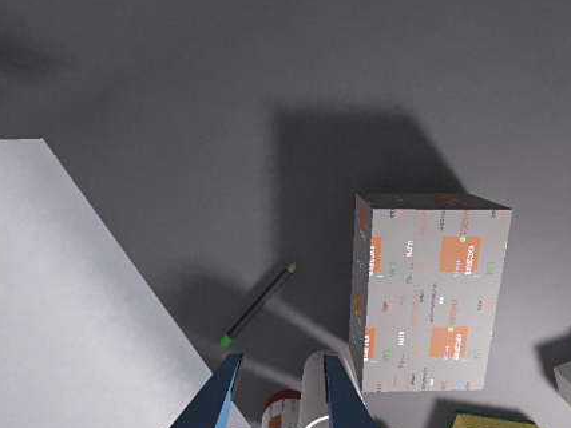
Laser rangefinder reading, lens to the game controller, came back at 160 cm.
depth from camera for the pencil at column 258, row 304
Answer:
~38.2 cm
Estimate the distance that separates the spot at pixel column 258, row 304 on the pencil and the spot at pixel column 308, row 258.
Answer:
~7.6 cm
